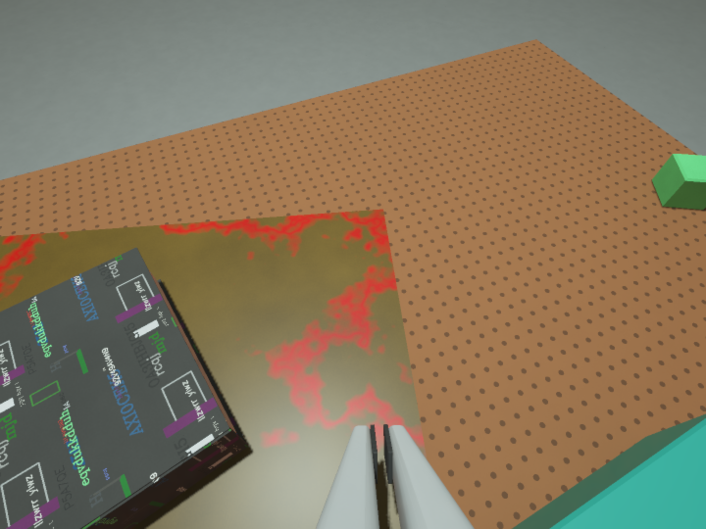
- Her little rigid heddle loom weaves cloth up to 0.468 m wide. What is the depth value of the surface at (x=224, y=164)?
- 0.333 m
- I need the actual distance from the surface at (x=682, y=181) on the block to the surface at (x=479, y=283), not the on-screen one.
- 0.162 m
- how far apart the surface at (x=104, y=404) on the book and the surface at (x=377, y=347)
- 0.139 m
